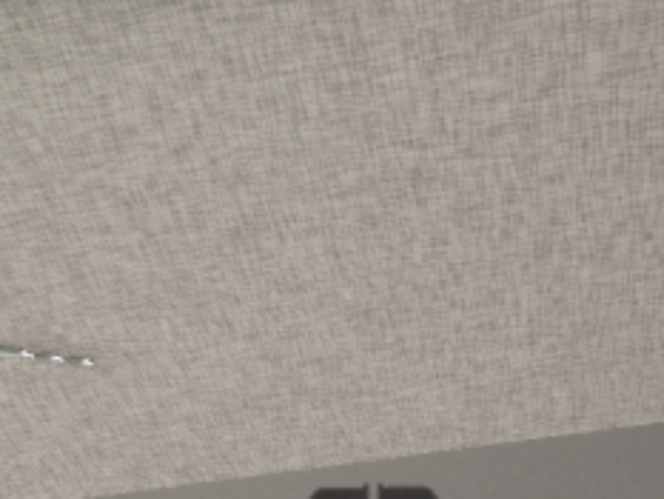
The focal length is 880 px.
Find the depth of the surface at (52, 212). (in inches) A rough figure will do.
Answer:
Around 16 inches
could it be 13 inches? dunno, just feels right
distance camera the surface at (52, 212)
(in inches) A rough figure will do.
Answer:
Around 16 inches
